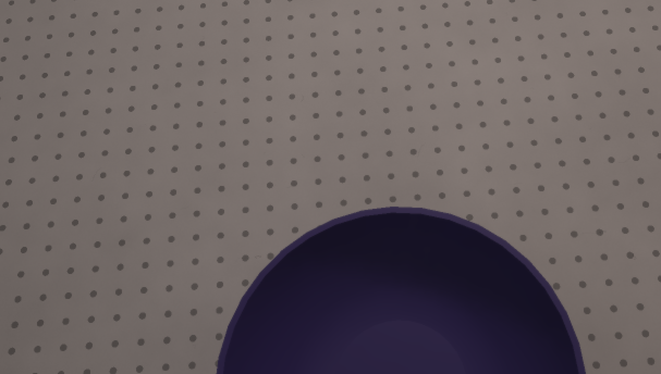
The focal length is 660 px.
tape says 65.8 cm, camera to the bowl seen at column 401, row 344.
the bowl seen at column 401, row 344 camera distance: 65.8 cm
